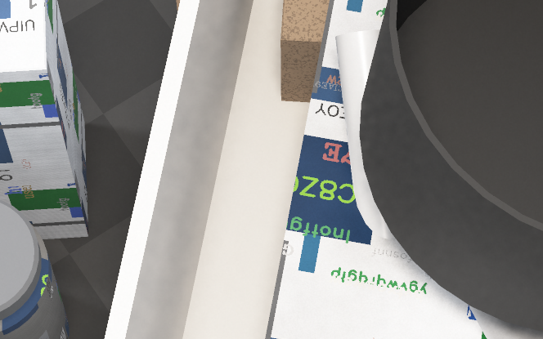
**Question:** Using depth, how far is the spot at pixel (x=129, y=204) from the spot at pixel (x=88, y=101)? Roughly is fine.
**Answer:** 0.07 m

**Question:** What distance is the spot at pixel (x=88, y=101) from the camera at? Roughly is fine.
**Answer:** 1.17 m

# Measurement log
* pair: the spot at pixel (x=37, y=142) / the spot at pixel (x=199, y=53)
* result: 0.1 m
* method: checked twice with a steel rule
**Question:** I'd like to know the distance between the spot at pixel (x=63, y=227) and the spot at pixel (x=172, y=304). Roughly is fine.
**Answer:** 0.11 m

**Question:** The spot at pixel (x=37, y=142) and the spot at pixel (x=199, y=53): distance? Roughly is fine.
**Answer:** 0.1 m

